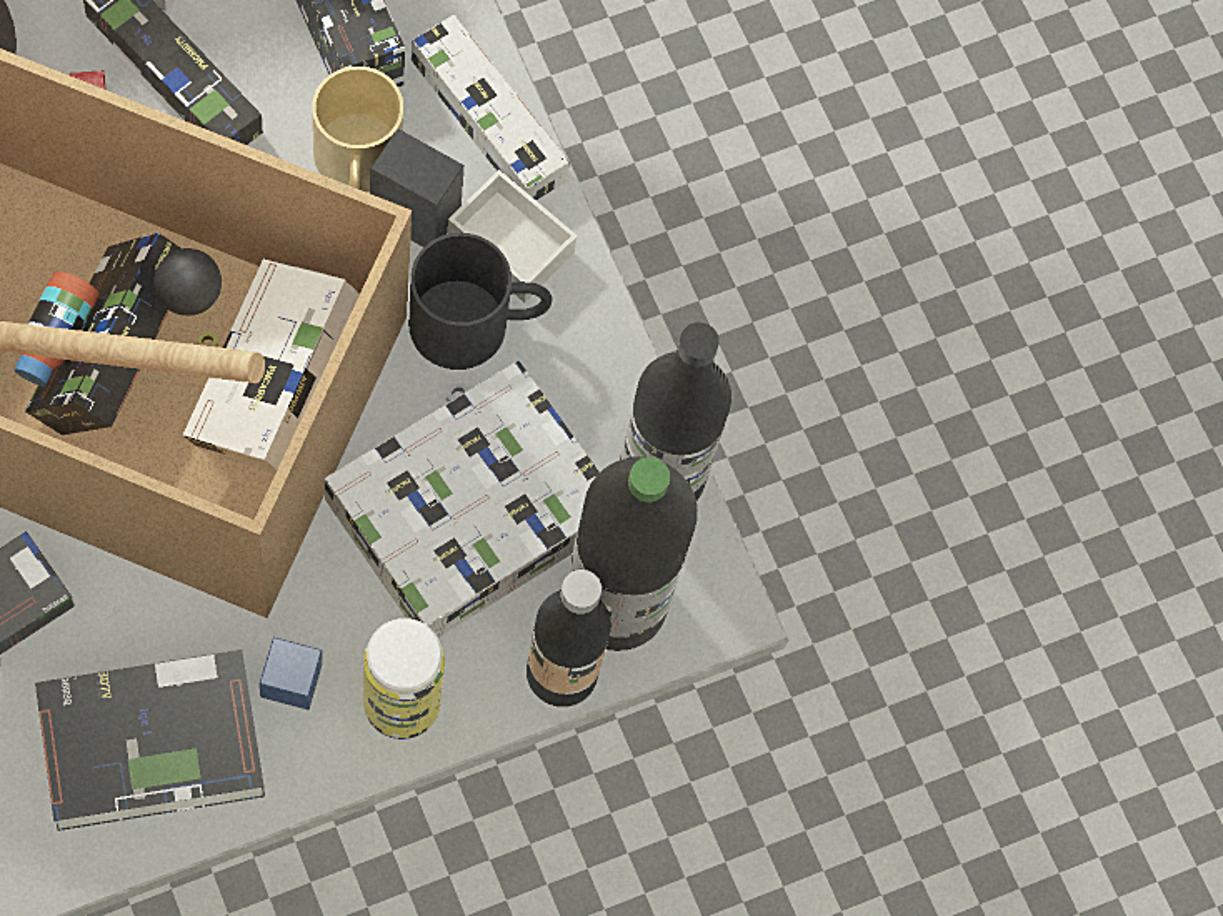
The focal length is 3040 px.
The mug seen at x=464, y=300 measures 0.11 m across.
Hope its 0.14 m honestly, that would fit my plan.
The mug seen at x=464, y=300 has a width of 0.11 m.
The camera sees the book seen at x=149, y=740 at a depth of 2.48 m.
